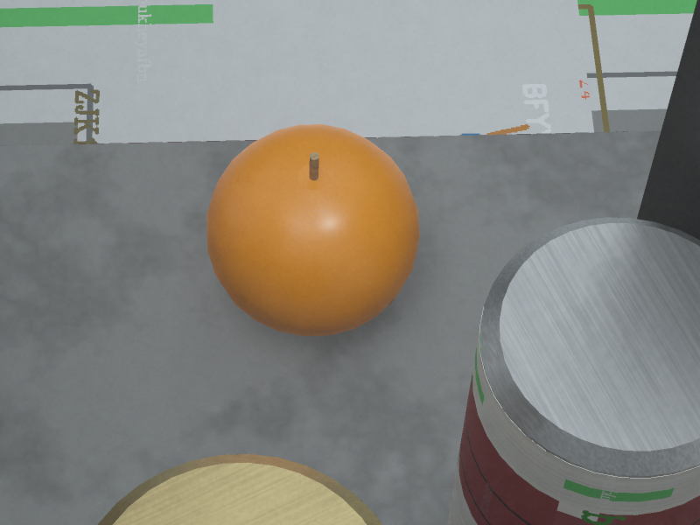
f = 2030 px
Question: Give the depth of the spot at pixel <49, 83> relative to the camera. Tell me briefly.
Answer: The spot at pixel <49, 83> has a depth from the camera of 63.3cm.

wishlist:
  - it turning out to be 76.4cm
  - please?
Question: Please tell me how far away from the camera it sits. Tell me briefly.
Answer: The distance from the camera to the spot at pixel <49, 83> is 63.3cm.

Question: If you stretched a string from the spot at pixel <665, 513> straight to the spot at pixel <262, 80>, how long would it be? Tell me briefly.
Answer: The spot at pixel <665, 513> and the spot at pixel <262, 80> are 23.1cm apart.

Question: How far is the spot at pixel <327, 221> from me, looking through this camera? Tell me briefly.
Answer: The camera sees the spot at pixel <327, 221> at a depth of 54.7cm.

